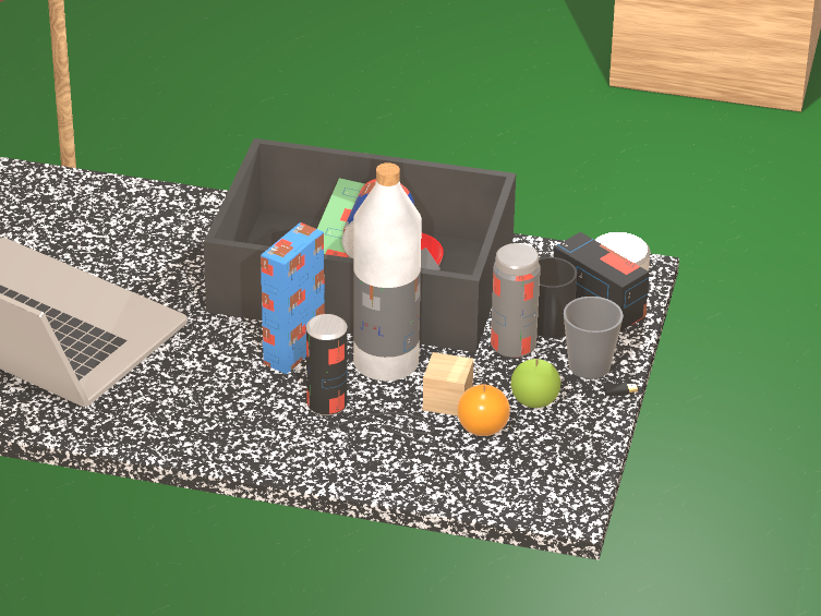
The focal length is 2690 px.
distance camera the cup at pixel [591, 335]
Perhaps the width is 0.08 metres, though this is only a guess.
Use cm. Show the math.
Real size ~ 6.7 cm
Edges: (566, 337), (617, 337)
Size in pixels = 617 - 566 = 51 px
Depth = focal length * real size / size in pixels = 2690 * 6.7 / 51 = 353.4 cm
